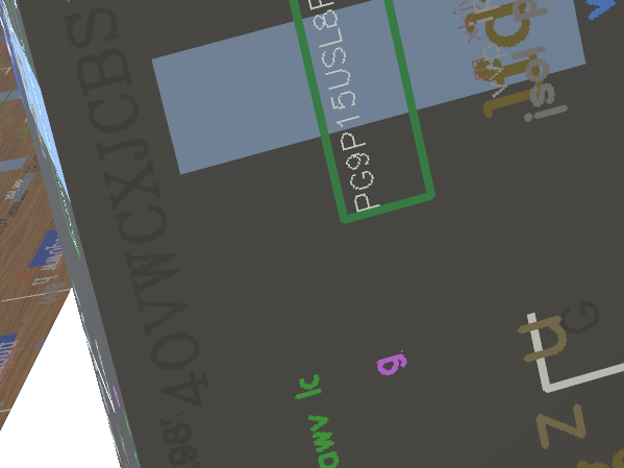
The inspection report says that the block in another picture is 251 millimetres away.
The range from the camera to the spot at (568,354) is 352 millimetres.
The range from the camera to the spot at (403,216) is 343 millimetres.
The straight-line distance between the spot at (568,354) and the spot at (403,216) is 27 millimetres.
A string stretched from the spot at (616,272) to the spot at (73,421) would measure 236 millimetres.
